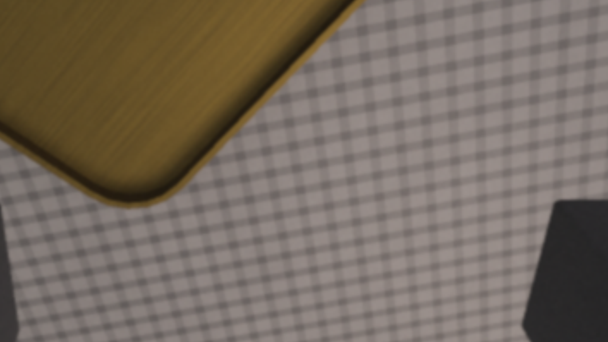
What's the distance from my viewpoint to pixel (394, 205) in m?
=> About 0.439 m.
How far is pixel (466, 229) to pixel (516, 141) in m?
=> About 0.065 m.
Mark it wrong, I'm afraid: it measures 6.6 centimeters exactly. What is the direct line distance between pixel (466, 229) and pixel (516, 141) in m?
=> 0.066 m.
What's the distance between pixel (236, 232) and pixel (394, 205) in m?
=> About 0.099 m.
